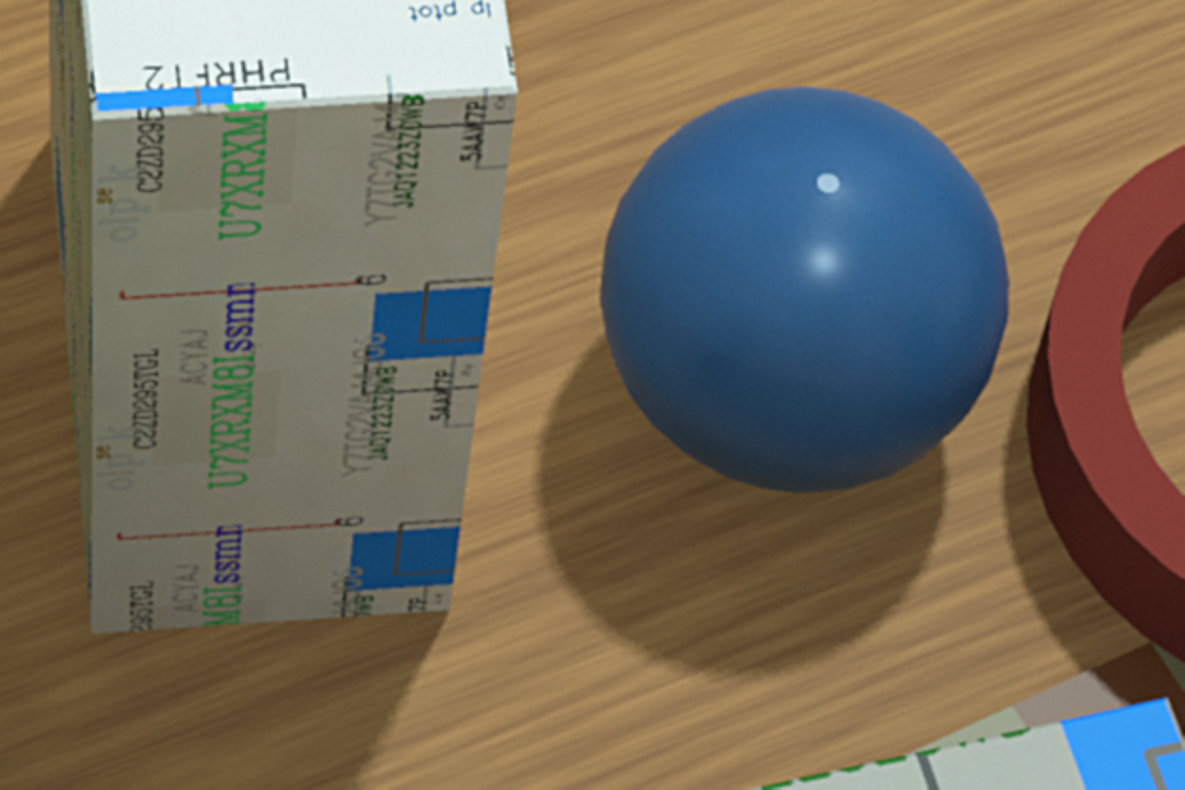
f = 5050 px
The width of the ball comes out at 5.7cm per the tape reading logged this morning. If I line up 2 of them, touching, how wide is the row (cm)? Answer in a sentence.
Going by the figure you gave, it's 11.4cm.
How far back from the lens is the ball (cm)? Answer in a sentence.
The ball is at a depth of 70cm.
